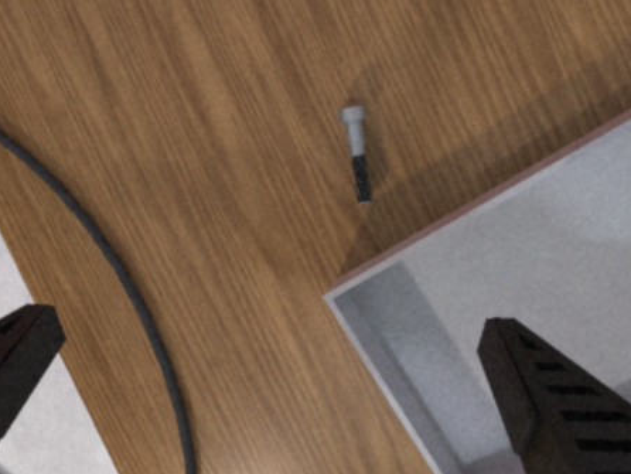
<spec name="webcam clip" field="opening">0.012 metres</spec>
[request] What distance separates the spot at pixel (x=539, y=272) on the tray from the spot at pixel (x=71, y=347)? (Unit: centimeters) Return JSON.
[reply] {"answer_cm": 18.7}
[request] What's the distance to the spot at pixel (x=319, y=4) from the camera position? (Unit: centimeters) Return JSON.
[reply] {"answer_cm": 14.8}
